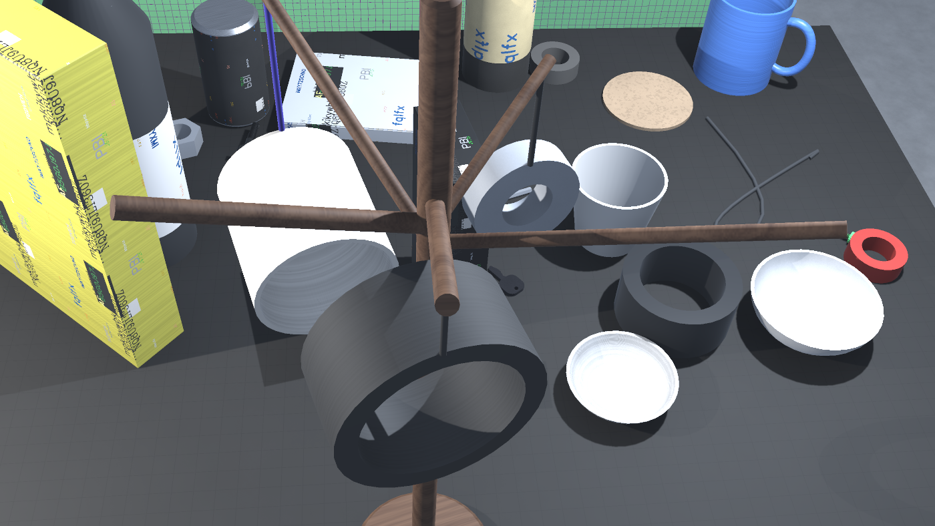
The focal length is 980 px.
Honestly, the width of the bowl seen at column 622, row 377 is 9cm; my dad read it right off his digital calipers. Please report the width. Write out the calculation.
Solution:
Actual size ≈ 9.0 cm (as stated)
So the width is 9.0 cm.
